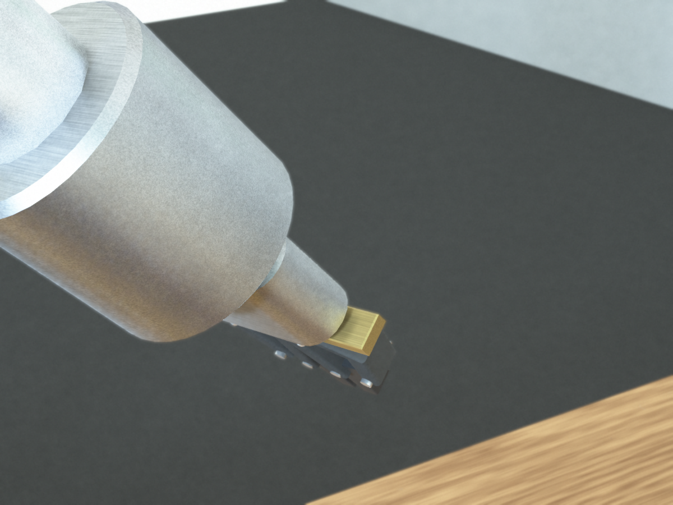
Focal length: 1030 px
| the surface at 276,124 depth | 3.54 meters |
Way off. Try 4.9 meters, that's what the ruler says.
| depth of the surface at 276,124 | 4.9 meters |
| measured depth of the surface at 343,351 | 0.49 meters |
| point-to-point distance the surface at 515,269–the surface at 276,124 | 1.65 meters |
